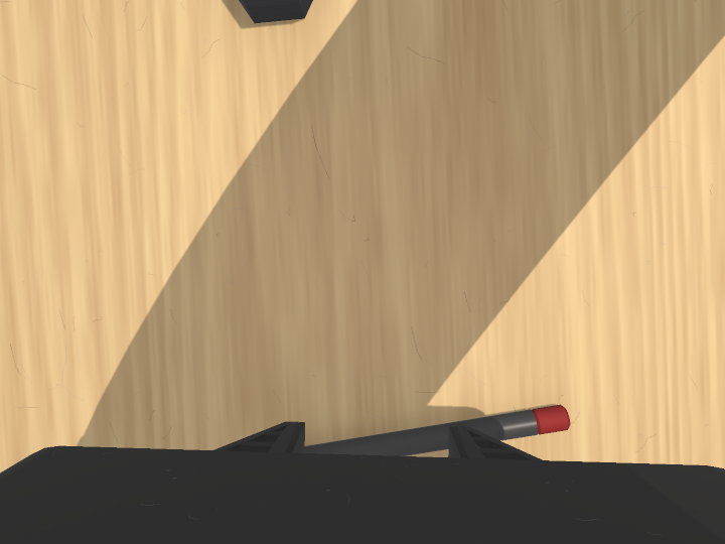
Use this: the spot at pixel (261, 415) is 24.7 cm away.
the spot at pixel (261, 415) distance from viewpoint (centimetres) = 24.7
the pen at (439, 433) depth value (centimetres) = 23.3
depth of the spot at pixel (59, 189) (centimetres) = 24.7
